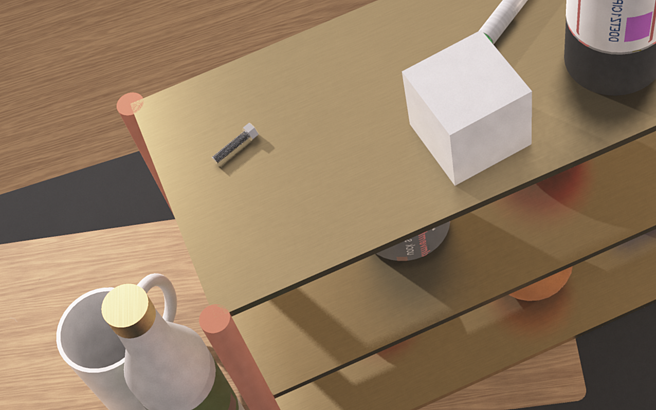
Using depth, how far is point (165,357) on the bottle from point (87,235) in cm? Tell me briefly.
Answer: Close to 30 cm.
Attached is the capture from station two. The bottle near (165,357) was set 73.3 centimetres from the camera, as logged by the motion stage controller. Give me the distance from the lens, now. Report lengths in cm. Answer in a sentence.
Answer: It's 73.3 cm away.
